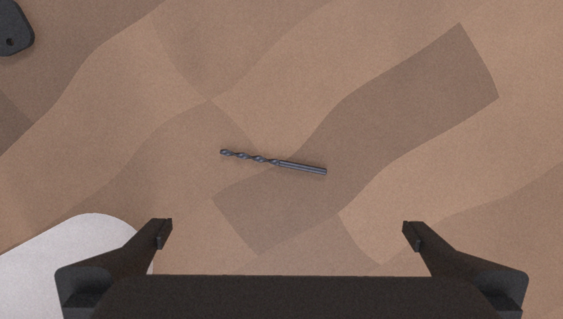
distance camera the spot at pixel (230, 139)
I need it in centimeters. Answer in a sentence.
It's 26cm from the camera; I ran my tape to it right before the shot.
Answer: The camera is 26cm from the spot at pixel (230, 139).
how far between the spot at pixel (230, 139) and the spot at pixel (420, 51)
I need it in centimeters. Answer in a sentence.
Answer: It comes to 14.2cm.
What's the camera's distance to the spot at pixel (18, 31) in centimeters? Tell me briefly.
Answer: 23.8cm from the camera.
